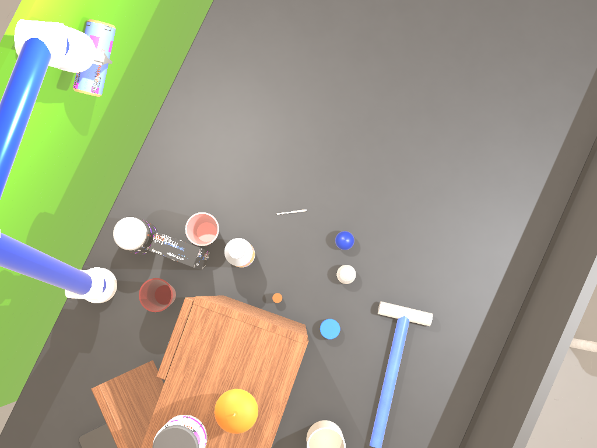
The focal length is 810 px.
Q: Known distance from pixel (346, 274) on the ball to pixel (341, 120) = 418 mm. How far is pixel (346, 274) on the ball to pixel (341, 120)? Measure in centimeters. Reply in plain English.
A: Measured point to point, pixel (346, 274) on the ball and pixel (341, 120) are 41.8 centimetres apart.
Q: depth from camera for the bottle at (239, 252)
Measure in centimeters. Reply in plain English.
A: Relative to the camera, the bottle at (239, 252) sits at a depth of 197.3 centimetres.
